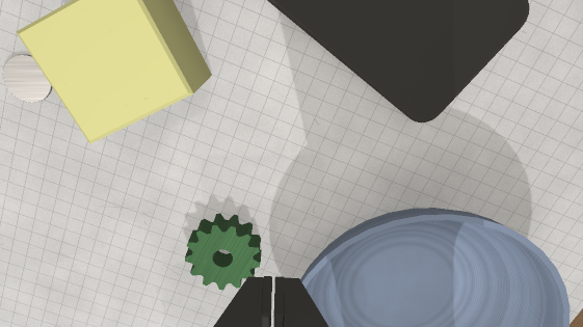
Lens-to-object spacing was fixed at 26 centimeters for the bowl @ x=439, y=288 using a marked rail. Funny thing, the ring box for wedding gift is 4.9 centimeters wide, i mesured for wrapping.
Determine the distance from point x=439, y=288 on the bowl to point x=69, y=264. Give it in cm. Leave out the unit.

22.3

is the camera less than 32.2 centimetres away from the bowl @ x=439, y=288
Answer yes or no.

yes

